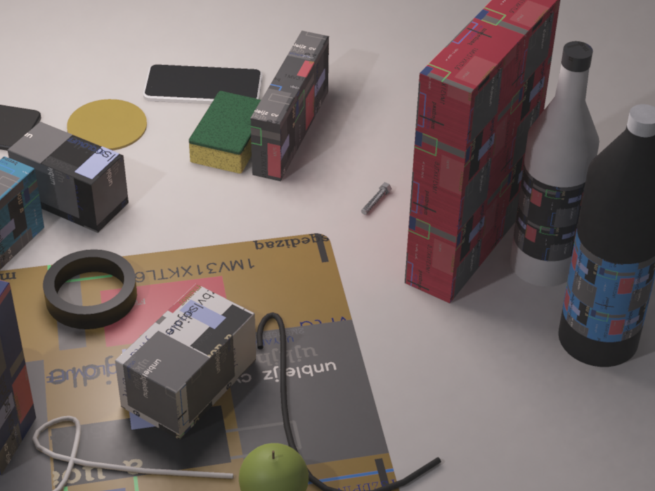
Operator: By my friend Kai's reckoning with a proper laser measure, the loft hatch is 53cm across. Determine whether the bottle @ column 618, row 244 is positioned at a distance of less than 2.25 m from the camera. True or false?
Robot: true
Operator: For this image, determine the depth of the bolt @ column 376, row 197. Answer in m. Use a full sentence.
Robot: The camera sees the bolt @ column 376, row 197 at a depth of 1.72 m.
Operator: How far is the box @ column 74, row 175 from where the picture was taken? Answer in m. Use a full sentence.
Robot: The box @ column 74, row 175 has a depth from the camera of 1.64 m.
